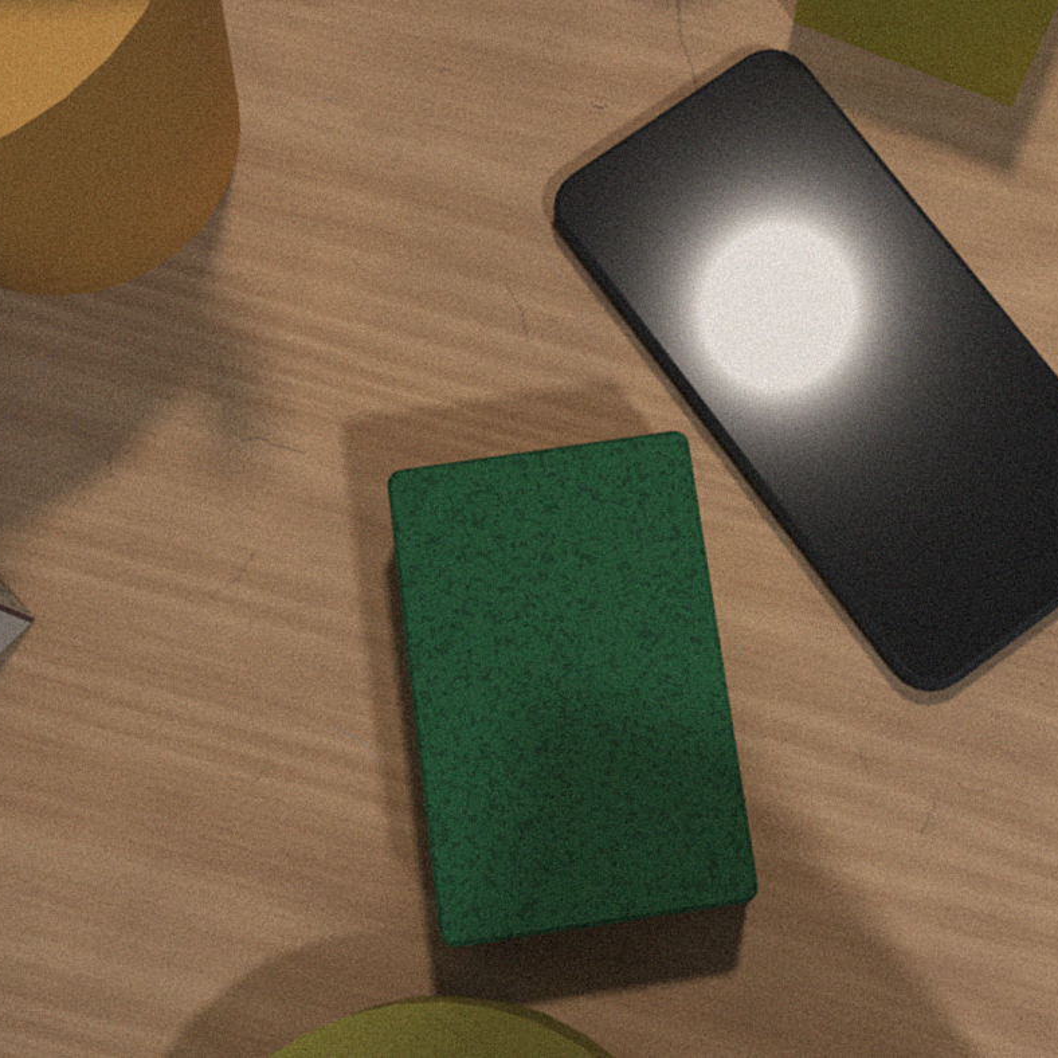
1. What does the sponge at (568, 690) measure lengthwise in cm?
Around 9.7 cm.
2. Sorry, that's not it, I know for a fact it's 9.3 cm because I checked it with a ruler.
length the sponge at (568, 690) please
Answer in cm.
9.3 cm.
